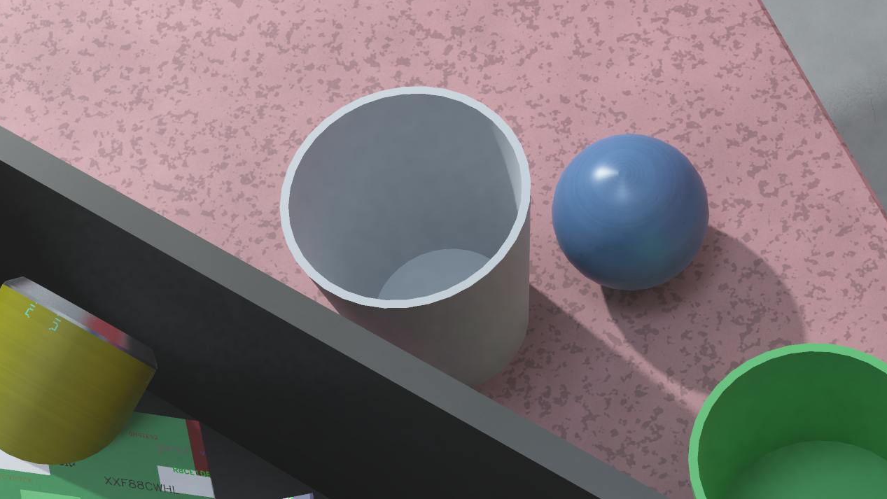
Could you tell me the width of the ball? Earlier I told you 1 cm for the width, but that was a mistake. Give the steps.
Distance ≈ 93.0 cm
Endpoints: (552, 212), (708, 212)
Size in the image = 708 - 552 = 156 px
Focal length ≈ 2600 px
Real size = distance · size in the image / focal length = 93.0 · 156 / 2600 = 5.6 cm
